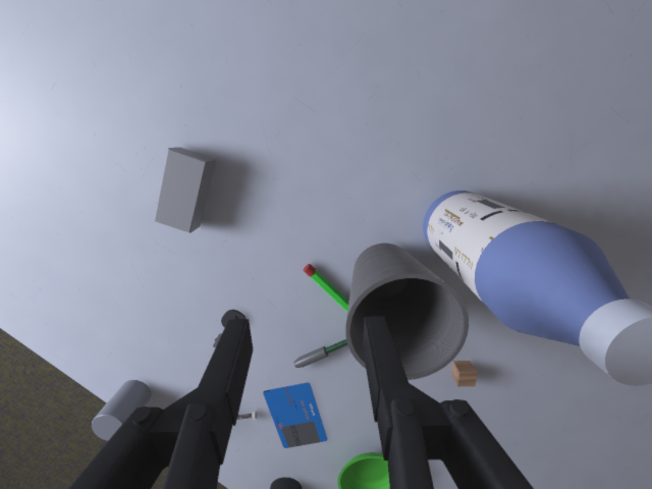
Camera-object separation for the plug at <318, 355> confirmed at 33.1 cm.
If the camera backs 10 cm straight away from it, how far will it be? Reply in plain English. Going by the figure you gave, it's 43.1 cm.
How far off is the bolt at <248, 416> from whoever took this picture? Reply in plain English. Along the camera's viewing axis, the bolt at <248, 416> is 36.3 cm out.
